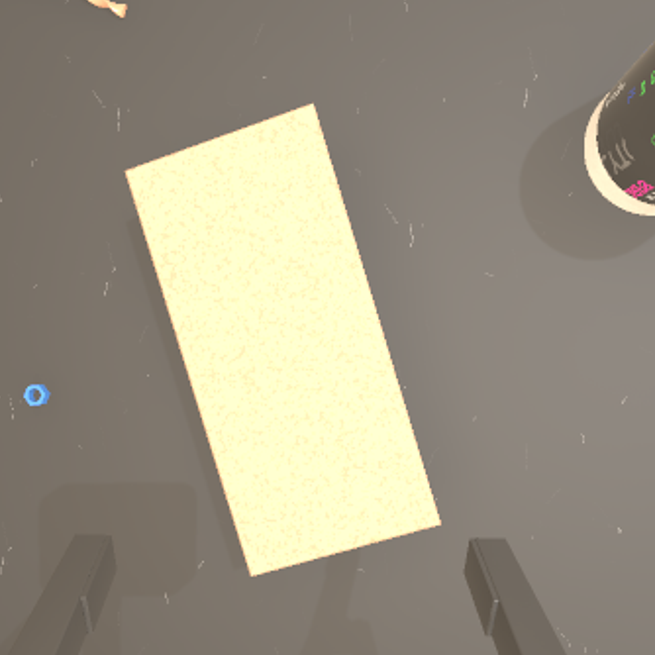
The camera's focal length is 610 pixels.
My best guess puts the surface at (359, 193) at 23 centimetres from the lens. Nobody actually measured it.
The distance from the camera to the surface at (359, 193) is 29 centimetres.
